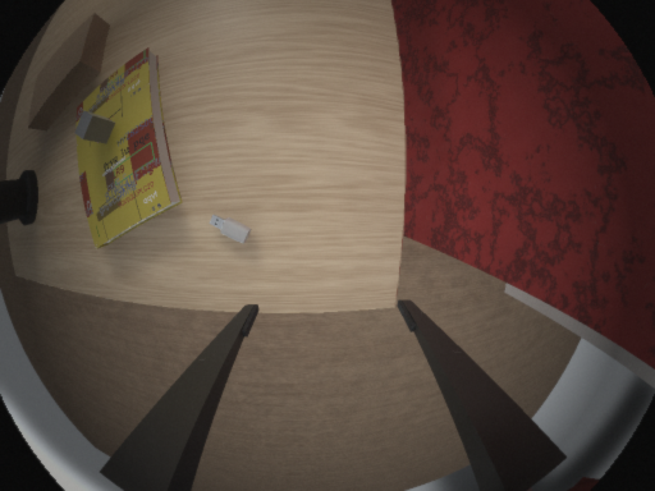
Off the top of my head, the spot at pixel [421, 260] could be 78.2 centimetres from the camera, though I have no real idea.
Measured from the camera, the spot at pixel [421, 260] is 92.8 centimetres away.
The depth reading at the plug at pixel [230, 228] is 16.3 centimetres.
